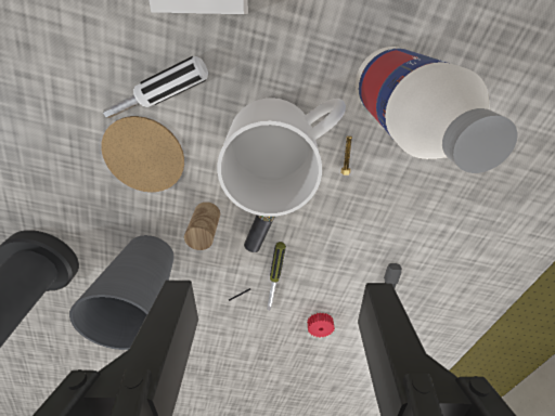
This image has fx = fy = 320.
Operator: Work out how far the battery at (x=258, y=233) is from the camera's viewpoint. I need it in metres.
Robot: Approximately 0.369 m
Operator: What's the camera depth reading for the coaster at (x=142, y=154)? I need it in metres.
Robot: Approximately 0.335 m
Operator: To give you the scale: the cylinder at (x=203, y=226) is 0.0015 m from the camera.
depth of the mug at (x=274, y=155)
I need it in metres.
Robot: Approximately 0.335 m
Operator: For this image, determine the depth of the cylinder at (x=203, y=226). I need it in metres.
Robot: About 0.33 m, going by the photo. Is 0.0015 m a typo?
